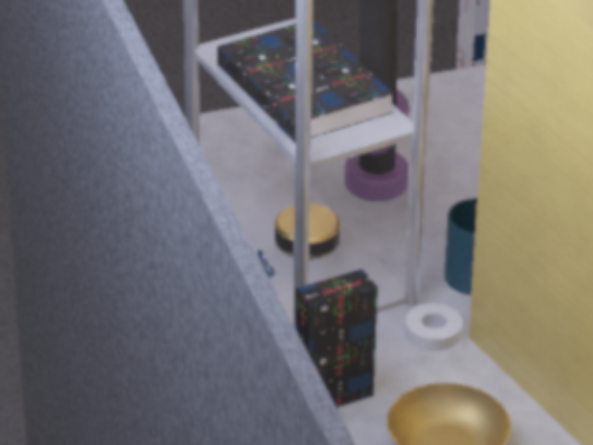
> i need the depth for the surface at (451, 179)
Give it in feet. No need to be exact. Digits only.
11
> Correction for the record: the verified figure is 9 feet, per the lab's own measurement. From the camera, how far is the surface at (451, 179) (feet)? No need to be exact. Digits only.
9
